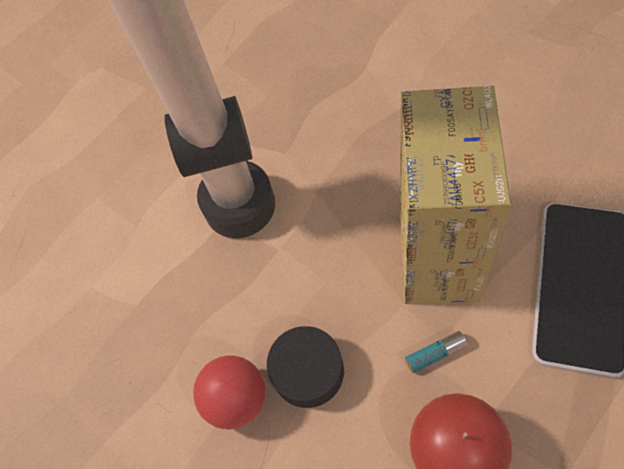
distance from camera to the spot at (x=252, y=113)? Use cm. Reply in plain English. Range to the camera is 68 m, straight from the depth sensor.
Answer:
It looks closer to 68.2cm, so I'd double-check that 68 m.
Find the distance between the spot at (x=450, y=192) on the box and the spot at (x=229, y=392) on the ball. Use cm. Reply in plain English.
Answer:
Approximately 22.3cm.
